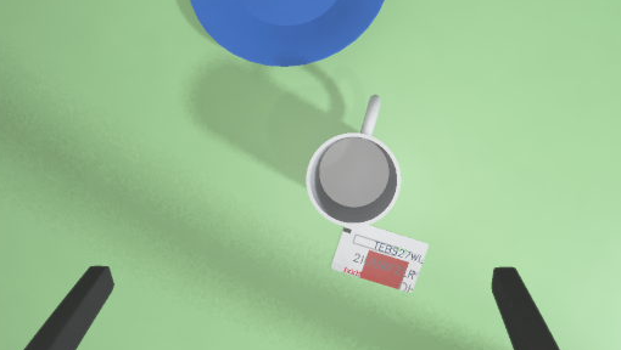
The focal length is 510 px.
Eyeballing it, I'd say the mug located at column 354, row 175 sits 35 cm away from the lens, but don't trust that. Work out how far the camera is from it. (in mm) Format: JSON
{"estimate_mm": 492}
